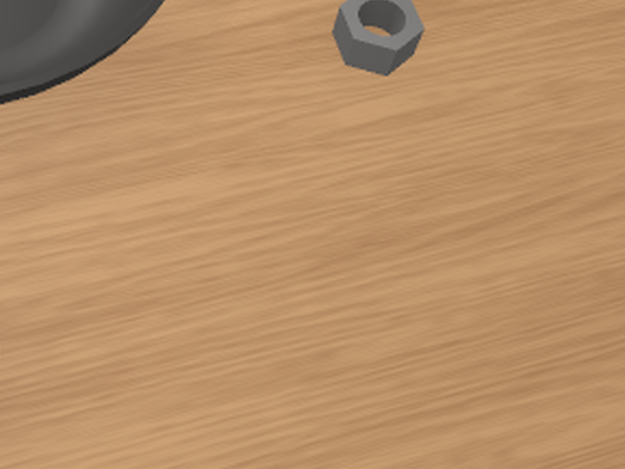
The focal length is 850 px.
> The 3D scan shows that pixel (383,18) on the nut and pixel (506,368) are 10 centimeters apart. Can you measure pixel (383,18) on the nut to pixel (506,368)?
10 centimeters.
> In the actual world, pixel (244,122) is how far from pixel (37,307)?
7 centimeters.
